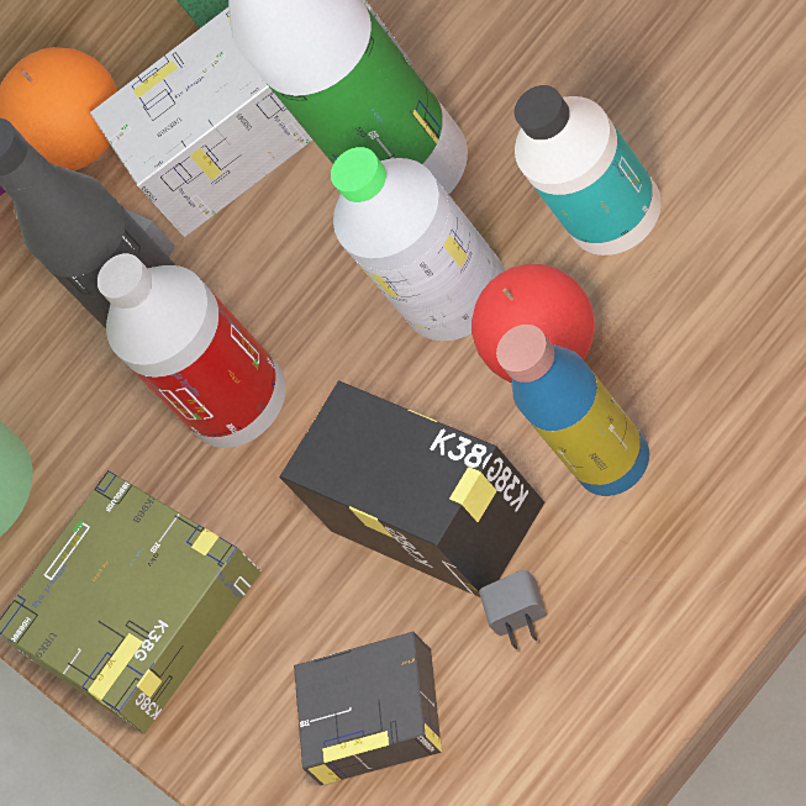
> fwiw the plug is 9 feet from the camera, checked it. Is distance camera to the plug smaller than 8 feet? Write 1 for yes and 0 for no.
0
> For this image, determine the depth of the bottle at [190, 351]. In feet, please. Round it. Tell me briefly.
That's 9 feet.
